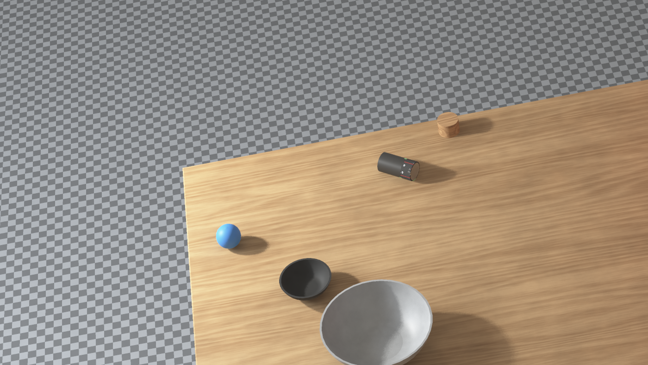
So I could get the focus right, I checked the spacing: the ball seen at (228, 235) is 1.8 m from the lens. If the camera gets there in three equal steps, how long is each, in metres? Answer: 0.6 m.
